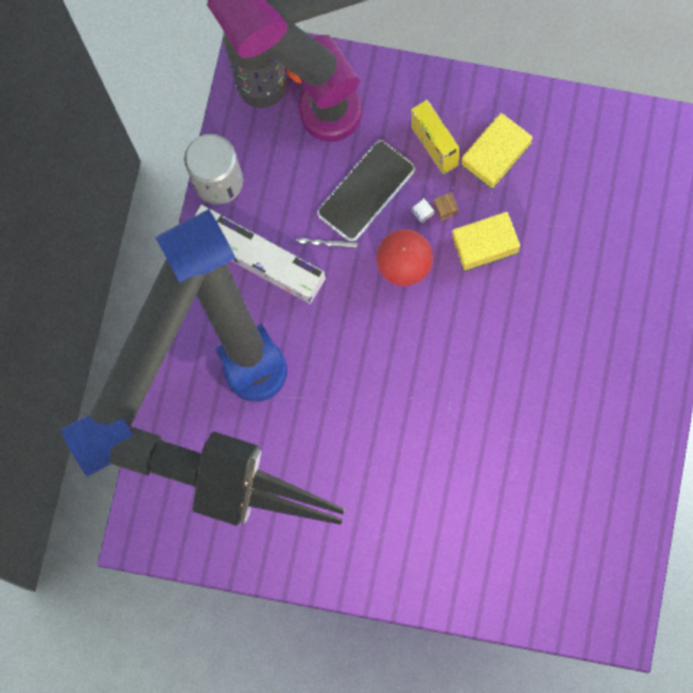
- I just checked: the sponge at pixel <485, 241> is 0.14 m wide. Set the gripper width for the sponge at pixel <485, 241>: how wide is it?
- 0.14 m
